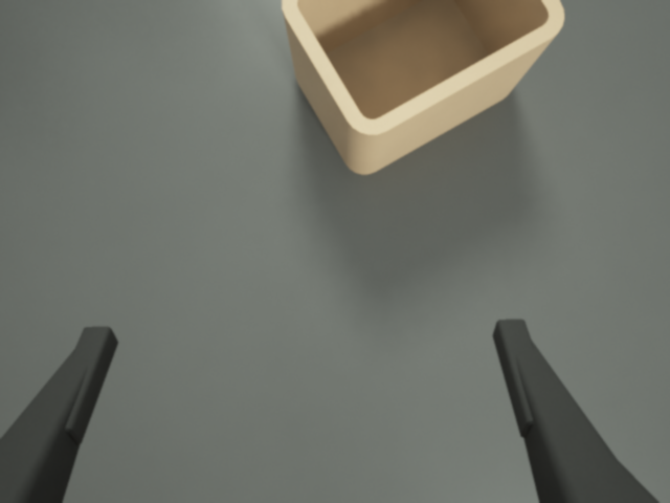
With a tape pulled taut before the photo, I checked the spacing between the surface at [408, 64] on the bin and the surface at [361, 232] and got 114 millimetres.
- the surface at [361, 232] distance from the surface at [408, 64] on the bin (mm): 114
